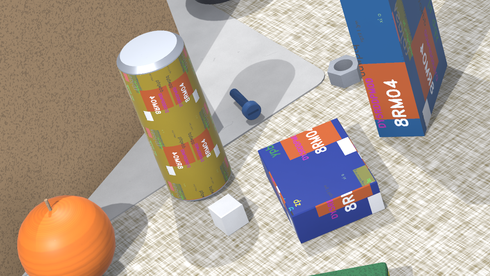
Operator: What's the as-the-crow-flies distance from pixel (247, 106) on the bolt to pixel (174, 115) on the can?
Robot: ~4.9 inches
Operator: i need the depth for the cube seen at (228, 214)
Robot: ~41.3 inches
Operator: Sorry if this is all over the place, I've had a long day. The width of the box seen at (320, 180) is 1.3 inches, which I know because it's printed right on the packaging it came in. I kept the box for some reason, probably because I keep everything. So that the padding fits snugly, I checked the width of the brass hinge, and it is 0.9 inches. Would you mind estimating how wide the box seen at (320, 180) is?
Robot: 1.3 inches
